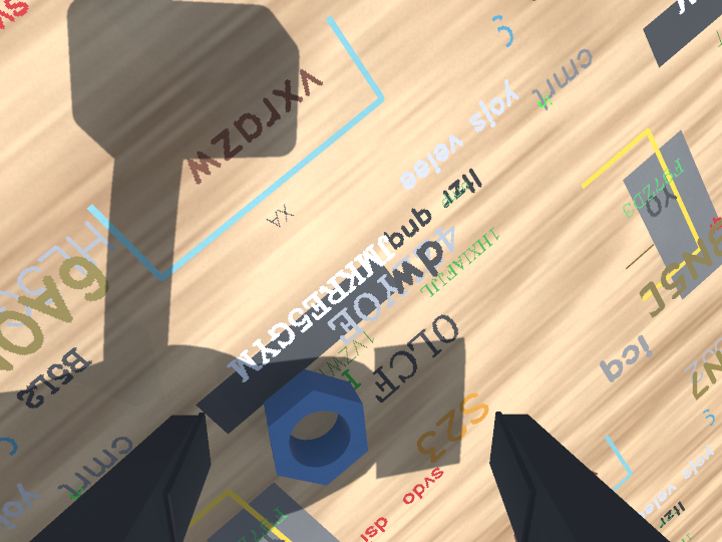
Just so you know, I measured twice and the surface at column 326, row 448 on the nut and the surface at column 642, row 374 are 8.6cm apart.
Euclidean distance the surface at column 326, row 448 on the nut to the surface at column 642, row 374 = 8.6cm
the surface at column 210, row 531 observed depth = 10.8cm
